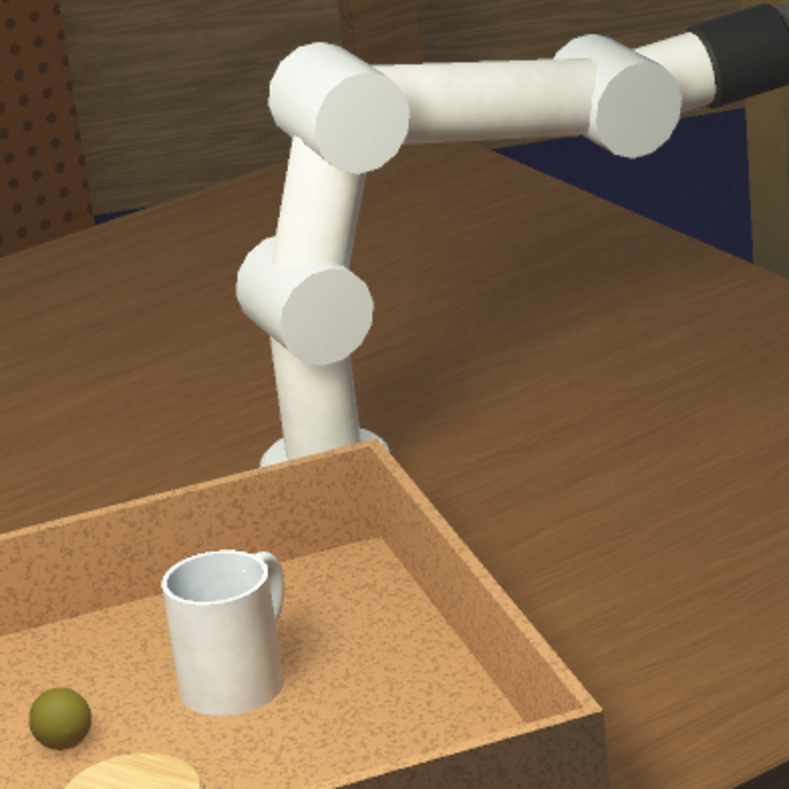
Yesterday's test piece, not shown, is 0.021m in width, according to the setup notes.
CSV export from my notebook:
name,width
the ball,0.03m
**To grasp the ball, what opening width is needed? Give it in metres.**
0.03m

